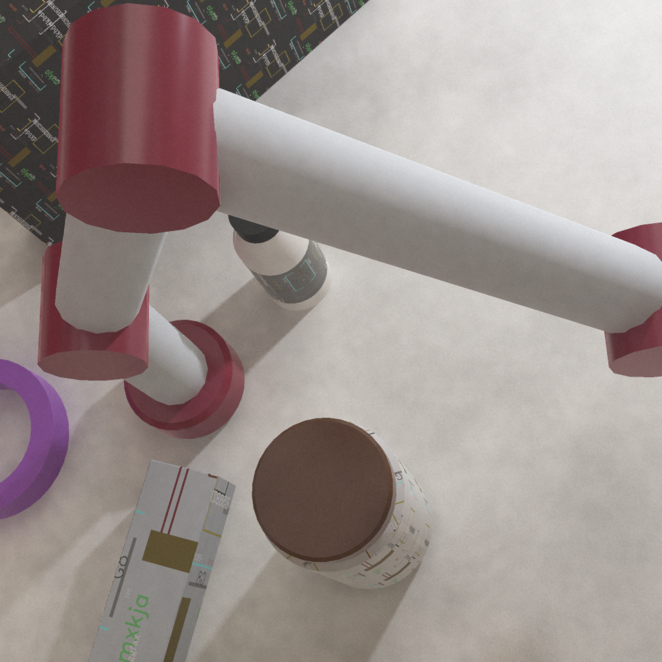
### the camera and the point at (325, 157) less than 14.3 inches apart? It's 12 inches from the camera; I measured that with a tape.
Yep

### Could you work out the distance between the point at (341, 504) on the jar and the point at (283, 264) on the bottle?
Around 5.3 inches

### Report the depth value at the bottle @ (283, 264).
Around 19.3 inches

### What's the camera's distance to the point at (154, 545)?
Around 19.5 inches

